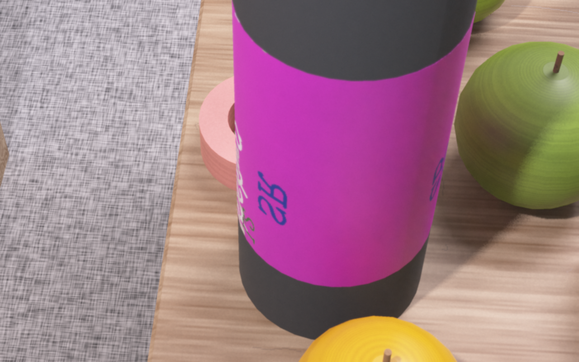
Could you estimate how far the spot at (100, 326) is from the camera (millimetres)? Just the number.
1203
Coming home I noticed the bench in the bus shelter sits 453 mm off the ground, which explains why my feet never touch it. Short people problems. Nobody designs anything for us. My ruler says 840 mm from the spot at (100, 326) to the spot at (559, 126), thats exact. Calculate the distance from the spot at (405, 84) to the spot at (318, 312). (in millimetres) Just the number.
127
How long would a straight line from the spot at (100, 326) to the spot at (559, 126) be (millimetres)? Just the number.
840
